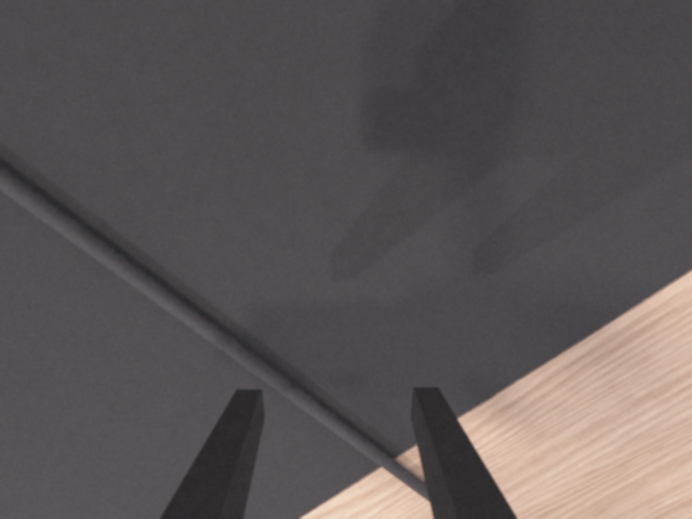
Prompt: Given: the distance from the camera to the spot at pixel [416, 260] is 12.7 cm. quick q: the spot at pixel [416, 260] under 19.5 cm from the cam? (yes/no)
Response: Yes.

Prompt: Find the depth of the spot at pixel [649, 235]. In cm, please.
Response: 12.9 cm.

